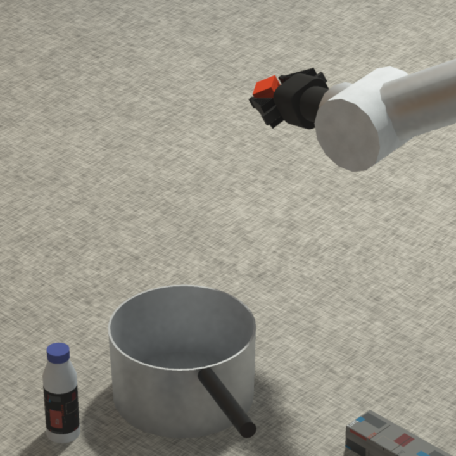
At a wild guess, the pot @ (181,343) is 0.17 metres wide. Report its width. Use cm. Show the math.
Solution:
Distance ≈ 258.7 cm
Edges: (111, 362), (255, 361)
Span in pixels = sqrt((255 - 111)^2 + (362 - 361)^2) = 144 px
Focal length ≈ 1930 px
Real span = distance * span in pixels / focal length = 258.7 * 144 / 1930 = 19.3 cm
